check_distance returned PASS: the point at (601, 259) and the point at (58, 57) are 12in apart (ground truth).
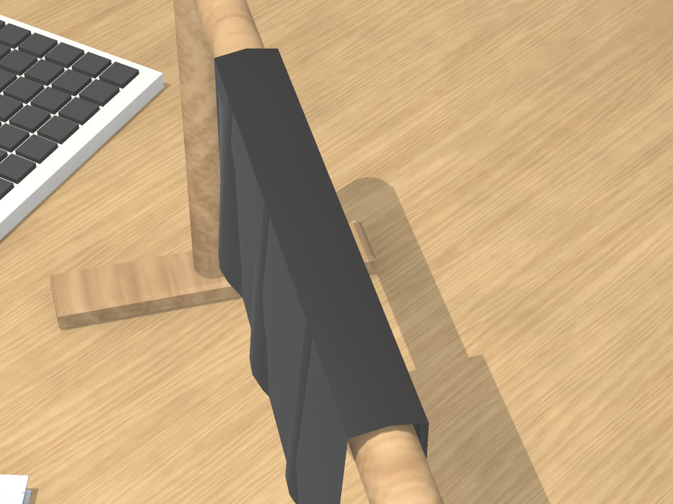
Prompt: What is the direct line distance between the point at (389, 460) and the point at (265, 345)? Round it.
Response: 4in.

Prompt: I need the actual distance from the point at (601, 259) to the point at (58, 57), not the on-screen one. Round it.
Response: 12in.

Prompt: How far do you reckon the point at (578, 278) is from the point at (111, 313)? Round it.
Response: 9in.

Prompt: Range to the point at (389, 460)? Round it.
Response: 17in.

